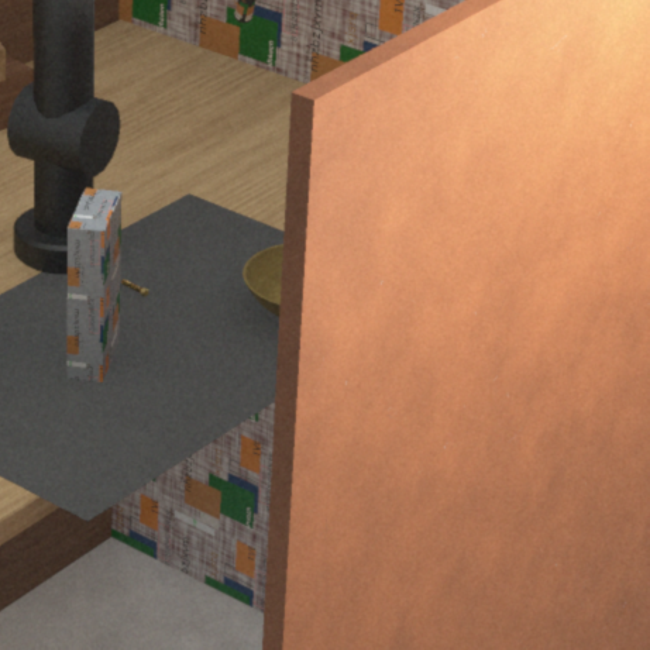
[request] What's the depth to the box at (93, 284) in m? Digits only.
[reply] 2.44
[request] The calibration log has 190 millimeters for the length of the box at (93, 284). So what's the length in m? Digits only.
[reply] 0.19
